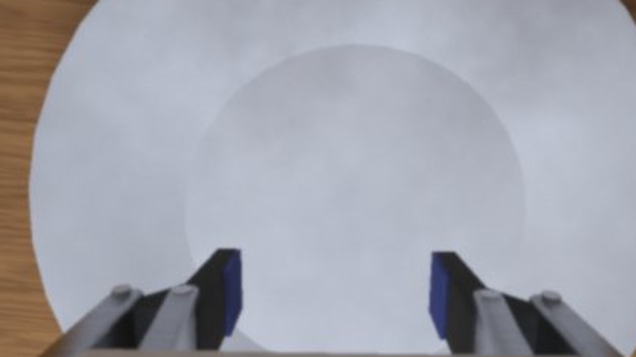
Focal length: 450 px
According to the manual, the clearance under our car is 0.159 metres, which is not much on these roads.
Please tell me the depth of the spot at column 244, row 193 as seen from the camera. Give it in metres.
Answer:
0.192m.
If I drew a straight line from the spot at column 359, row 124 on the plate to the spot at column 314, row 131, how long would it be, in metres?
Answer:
0.019m.
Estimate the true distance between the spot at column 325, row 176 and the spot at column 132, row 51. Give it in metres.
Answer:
0.089m.
